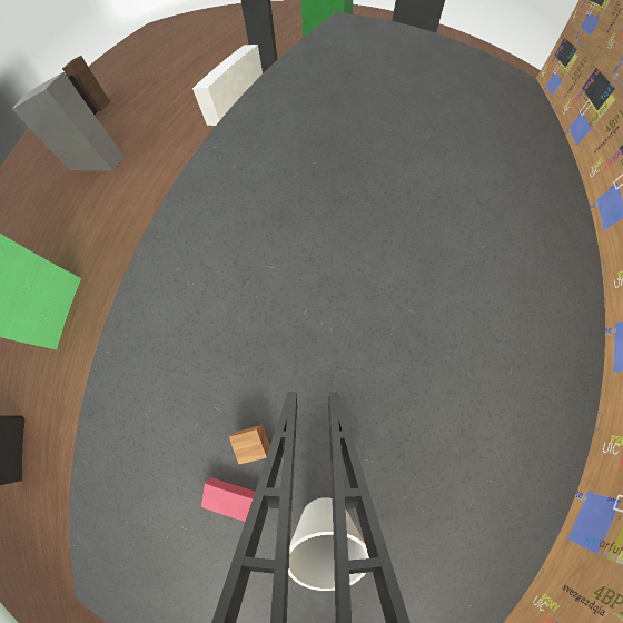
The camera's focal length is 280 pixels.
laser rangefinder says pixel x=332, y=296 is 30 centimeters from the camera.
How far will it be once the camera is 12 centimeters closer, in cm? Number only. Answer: 18
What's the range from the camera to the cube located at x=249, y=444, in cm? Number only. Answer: 23.7
